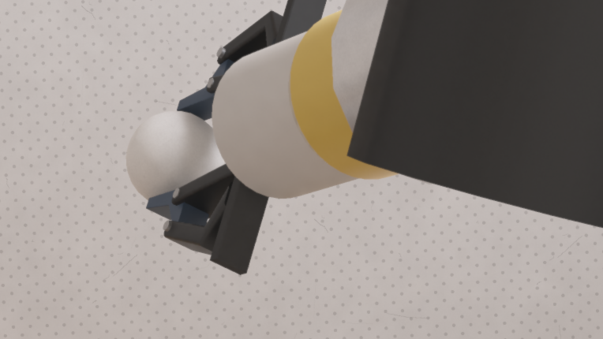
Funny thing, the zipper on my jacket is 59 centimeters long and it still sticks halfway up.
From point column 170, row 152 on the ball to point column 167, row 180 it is 1.2 centimeters.
